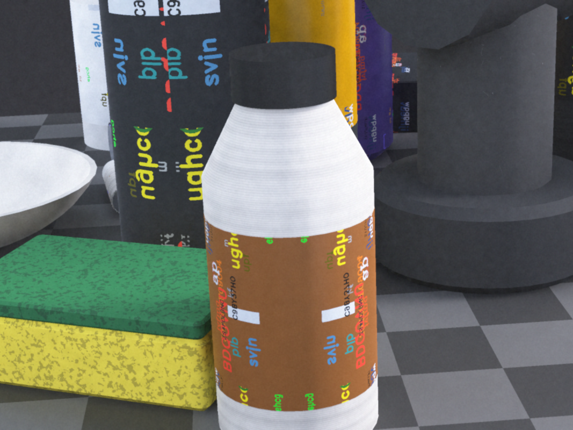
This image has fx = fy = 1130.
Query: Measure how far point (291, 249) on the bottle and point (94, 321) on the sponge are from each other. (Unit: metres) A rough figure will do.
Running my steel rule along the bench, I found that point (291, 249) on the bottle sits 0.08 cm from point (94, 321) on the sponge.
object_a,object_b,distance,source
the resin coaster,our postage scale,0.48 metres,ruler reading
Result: It looks closer to 0.08 metres, so I'd double-check that 0.08 cm.
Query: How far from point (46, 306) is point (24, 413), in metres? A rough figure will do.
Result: 0.03 metres
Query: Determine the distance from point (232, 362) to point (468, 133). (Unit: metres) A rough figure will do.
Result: 0.16 metres
